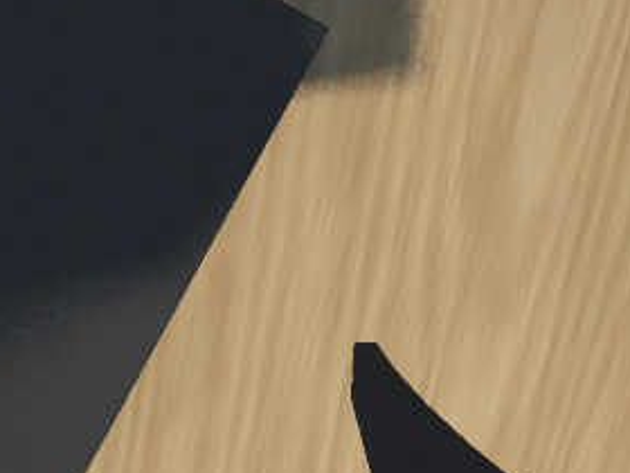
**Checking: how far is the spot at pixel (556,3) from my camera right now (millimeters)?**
351

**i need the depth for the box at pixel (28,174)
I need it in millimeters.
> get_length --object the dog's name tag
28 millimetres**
255

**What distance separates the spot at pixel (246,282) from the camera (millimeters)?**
358

